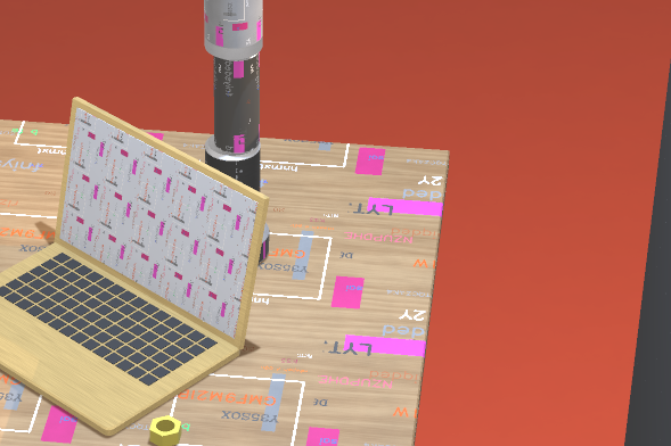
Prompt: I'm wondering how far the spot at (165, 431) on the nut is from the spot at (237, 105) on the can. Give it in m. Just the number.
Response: 0.41

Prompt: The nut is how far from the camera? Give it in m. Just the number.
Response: 2.65

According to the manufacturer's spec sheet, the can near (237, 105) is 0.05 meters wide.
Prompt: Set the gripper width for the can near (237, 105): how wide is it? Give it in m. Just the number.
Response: 0.05

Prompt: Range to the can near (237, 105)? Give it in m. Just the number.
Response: 2.71

